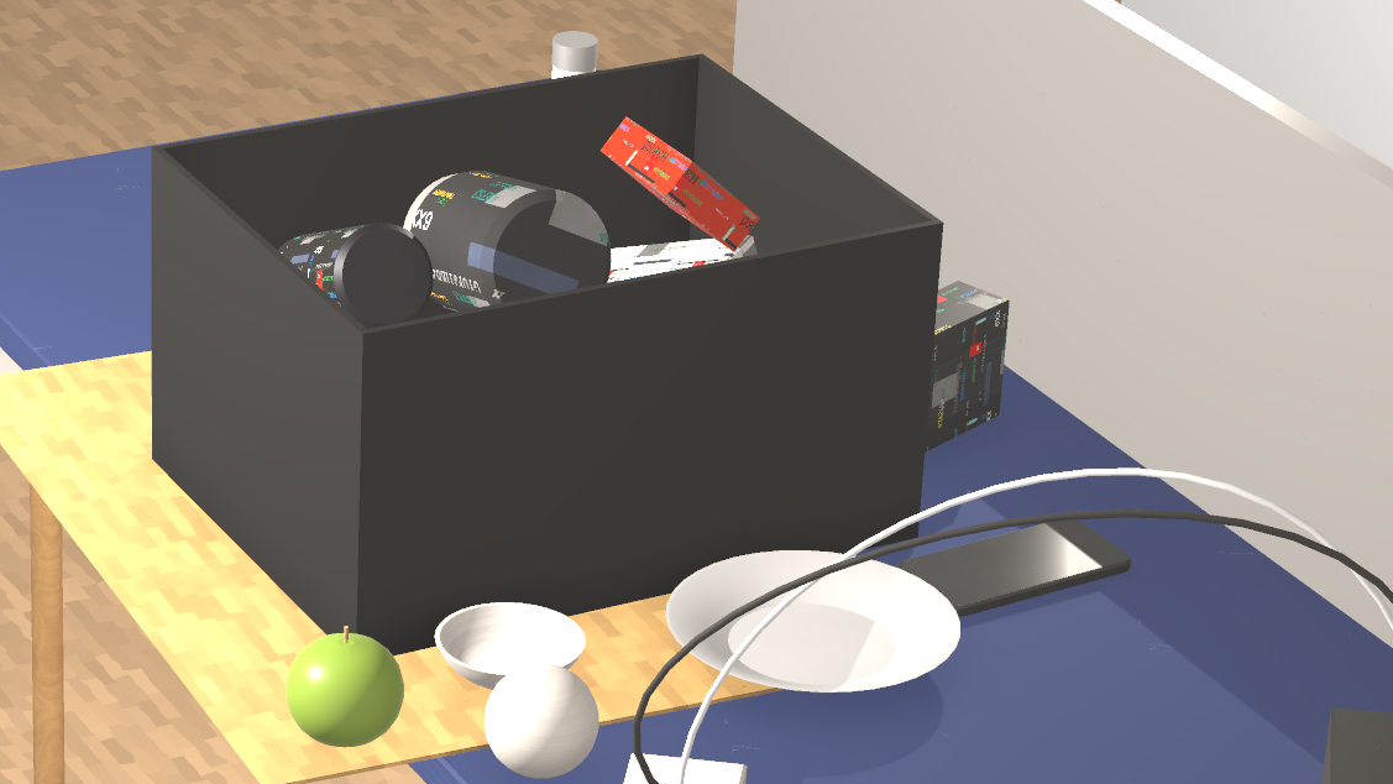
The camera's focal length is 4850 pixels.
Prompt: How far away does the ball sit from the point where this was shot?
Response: 2.77 m

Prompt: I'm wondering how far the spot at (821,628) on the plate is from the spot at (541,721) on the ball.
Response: 0.27 m

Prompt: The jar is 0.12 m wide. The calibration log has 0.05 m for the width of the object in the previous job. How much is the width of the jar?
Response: 0.12 m

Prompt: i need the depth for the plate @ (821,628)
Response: 3.18 m

